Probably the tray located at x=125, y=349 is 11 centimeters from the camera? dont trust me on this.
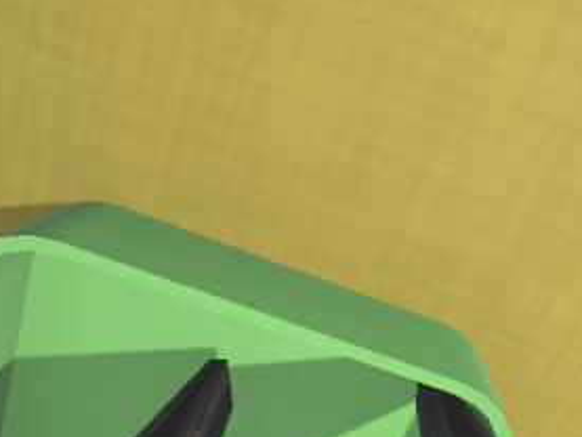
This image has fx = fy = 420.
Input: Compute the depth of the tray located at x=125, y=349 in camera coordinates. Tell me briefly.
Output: Roughly 13.2 centimeters from the viewpoint.
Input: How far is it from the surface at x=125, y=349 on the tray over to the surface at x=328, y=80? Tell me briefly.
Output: They're about 9.5 centimeters apart.
